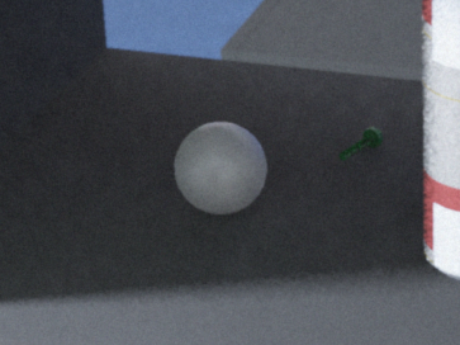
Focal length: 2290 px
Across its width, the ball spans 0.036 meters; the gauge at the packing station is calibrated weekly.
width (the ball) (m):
0.036
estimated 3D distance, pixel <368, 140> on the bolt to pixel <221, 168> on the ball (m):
0.093
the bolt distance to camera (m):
0.986
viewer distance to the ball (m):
0.913
